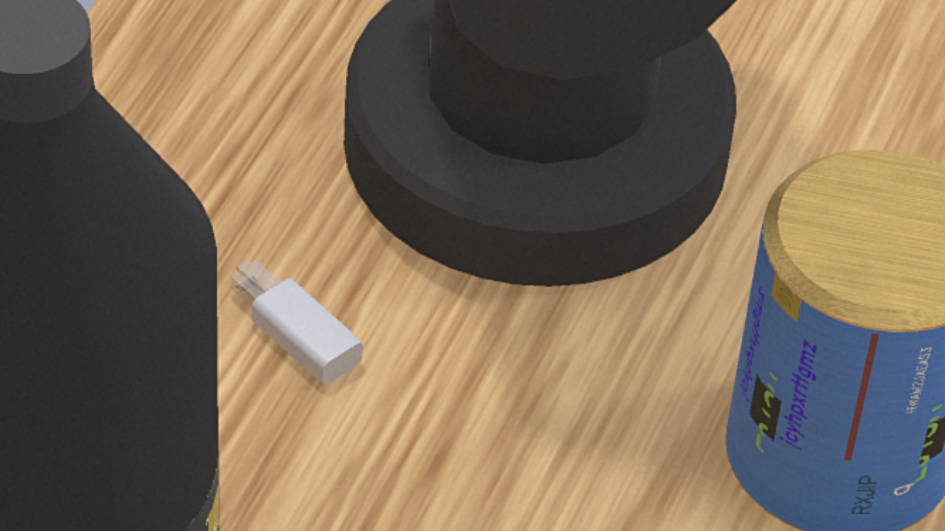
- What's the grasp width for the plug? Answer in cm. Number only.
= 2
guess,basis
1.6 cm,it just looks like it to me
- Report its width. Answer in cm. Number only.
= 2
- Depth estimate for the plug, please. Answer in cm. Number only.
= 110.1
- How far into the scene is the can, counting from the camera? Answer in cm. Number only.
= 98.4
